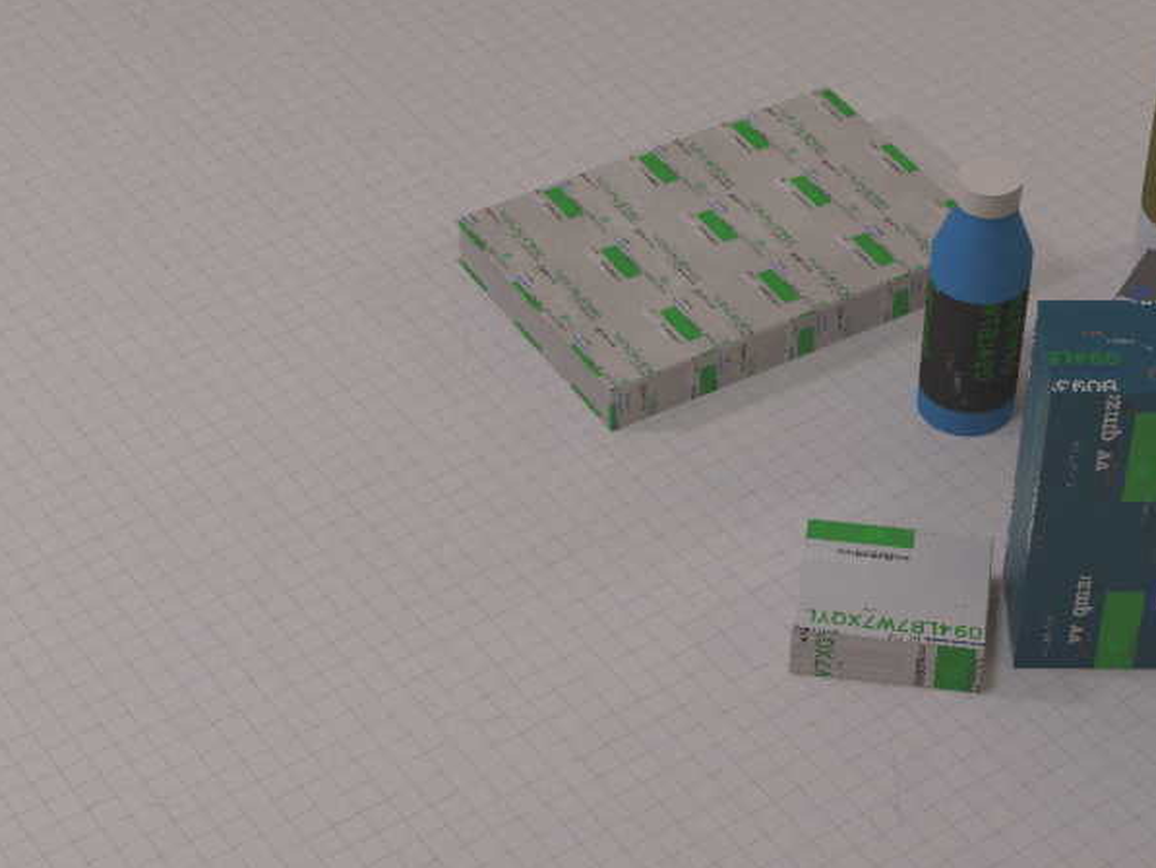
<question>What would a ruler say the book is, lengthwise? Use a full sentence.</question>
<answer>The true length of the book, not its pixel size, is 0.23m.</answer>
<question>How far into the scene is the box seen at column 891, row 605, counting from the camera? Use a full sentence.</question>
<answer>The range from the camera to the box seen at column 891, row 605 is 1.25m.</answer>
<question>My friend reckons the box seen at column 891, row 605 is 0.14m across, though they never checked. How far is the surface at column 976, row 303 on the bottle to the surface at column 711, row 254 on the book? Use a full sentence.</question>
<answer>The surface at column 976, row 303 on the bottle and the surface at column 711, row 254 on the book are 0.17m apart.</answer>
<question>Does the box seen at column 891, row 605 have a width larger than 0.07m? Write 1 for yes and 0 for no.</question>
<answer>1</answer>
